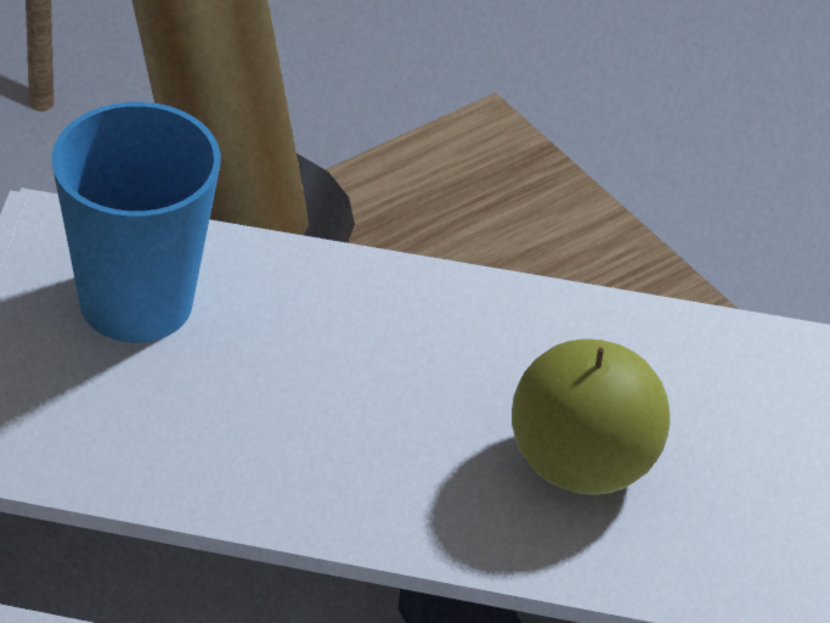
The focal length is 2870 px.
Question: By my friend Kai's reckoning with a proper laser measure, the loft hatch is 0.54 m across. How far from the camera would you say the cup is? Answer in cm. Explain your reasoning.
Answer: Real span ≈ 6.5 cm
Opposite edges: (66, 235), (210, 207)
Span in pixels = √((210 - 66)² + (235 - 207)²) = 147 px
Distance from the camera = focal length × real span / span in pixels = 2870 × 6.5 / 147 = 126.9 cm
